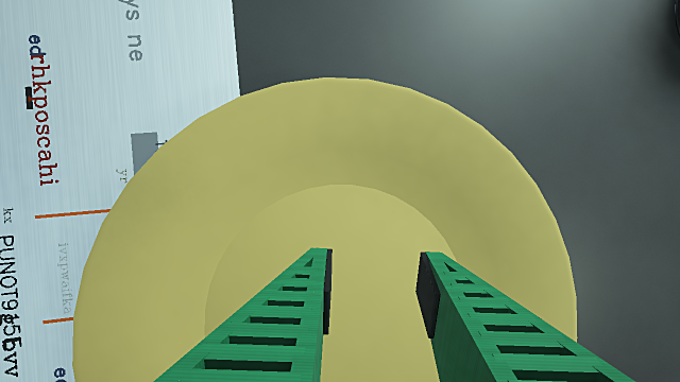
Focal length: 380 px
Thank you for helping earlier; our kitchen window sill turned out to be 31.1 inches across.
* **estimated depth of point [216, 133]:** 7.6 inches
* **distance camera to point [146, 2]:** 8.3 inches
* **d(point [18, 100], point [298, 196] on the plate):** 6.1 inches
